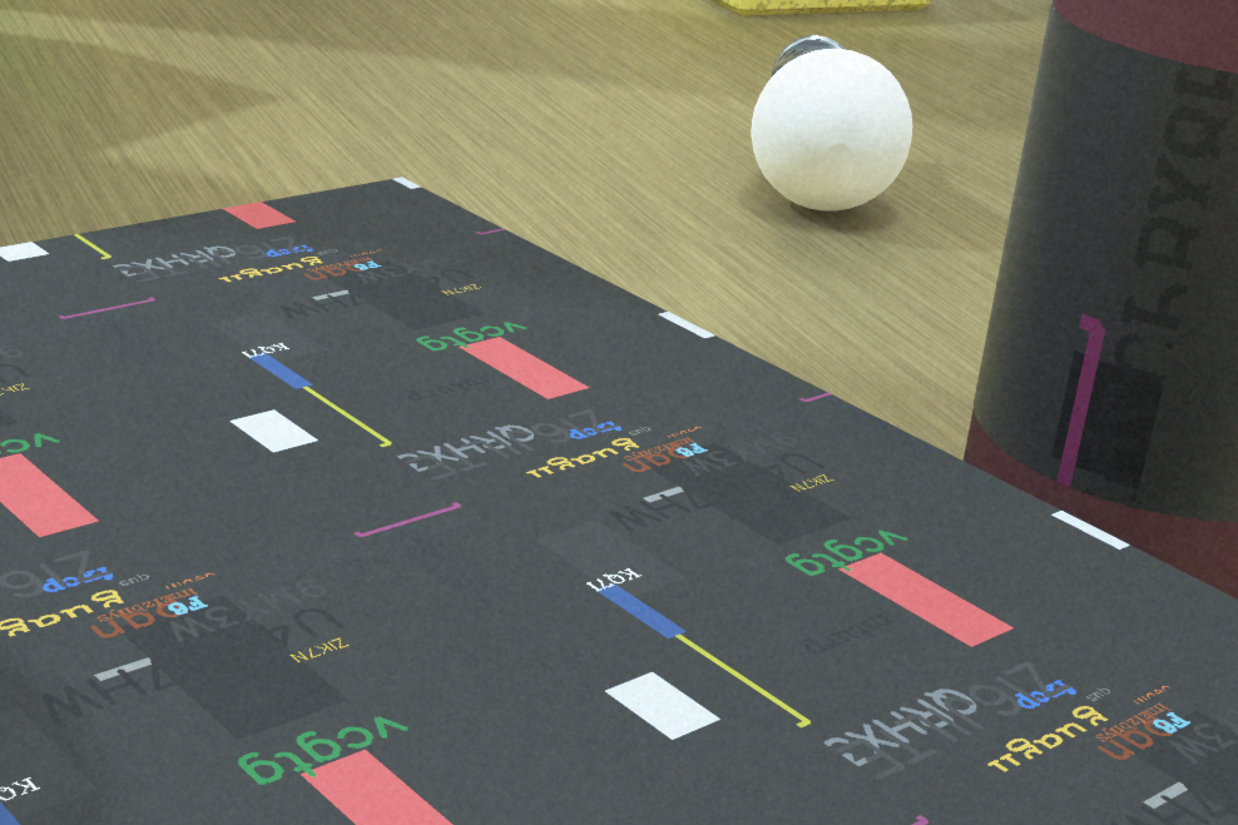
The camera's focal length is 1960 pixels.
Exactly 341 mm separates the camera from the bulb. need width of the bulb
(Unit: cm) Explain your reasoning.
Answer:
Distance ≈ 34.1 cm (as stated)
Edge pixels: (760, 95), (902, 164)
Span in the image = √((902 - 760)² + (164 - 95)²) = 158 px
True span = distance · span in the image / focal length = 34.1 · 158 / 1960 = 2.7 cm
